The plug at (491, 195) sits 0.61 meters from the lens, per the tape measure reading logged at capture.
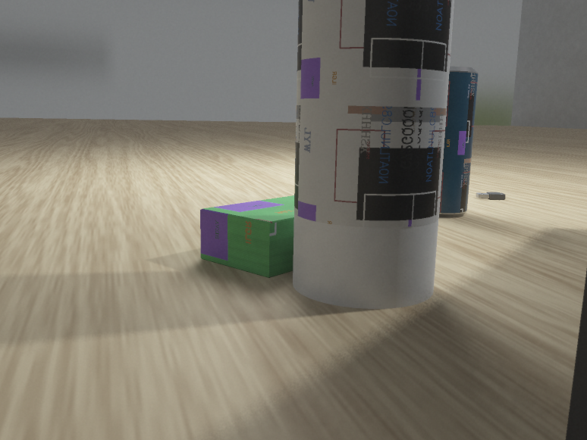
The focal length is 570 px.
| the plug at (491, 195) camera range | 0.61 meters |
